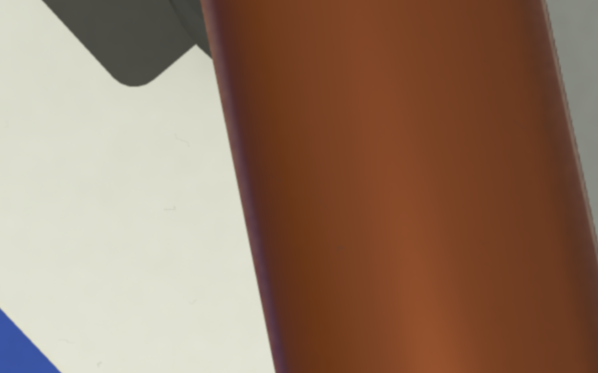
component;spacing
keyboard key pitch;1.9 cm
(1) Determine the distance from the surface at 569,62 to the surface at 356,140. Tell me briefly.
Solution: ~43 cm
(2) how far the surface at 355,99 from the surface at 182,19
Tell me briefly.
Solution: About 41.5 cm, straight-line.
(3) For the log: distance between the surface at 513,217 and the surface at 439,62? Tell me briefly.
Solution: 3.7 cm
